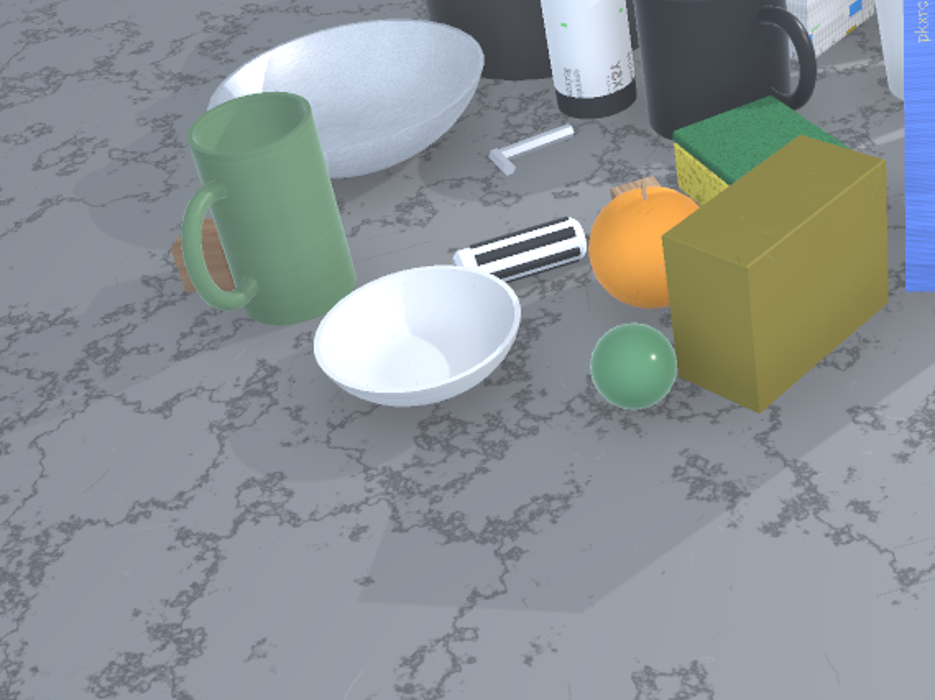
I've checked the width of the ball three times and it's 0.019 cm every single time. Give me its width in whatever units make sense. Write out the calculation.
0.019 cm can't be right, so I'll go by the picture.
Distance ≈ 66.7 cm
Edge pixels: (590, 366), (676, 366)
Span in the image = 676 - 590 = 86 px
Focal length ≈ 1470 px
True span = distance * span in the image / focal length = 66.7 * 86 / 1470 = 3.9 cm
